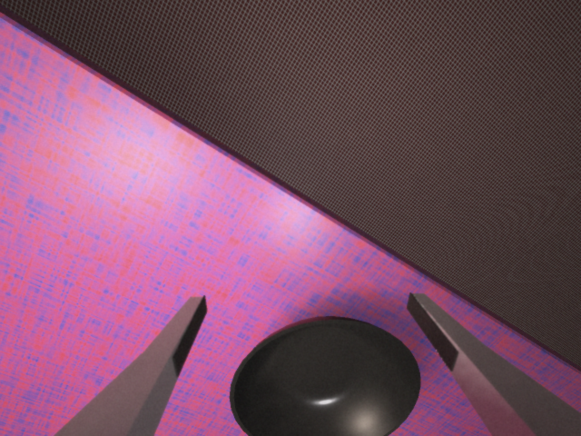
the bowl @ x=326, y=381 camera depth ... 18.8 cm.
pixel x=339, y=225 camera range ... 15.2 cm.
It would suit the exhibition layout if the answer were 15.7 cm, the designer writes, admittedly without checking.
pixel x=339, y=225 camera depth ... 15.2 cm.
